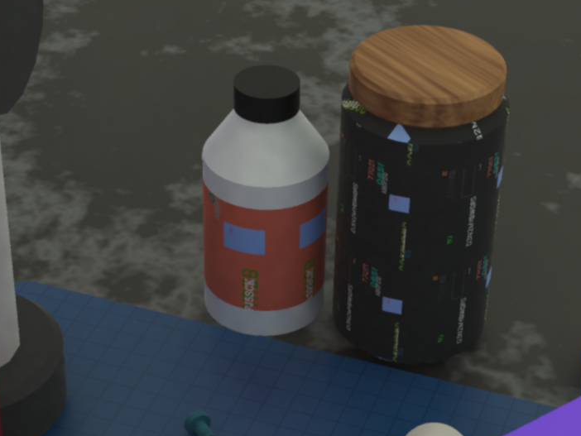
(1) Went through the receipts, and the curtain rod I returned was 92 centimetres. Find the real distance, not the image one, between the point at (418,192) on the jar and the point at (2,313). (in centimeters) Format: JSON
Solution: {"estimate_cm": 18.4}
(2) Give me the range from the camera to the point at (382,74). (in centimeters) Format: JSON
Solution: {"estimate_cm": 69.9}
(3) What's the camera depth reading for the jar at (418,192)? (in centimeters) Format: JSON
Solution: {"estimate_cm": 70.4}
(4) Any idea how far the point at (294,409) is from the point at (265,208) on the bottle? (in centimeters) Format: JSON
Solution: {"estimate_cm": 9.1}
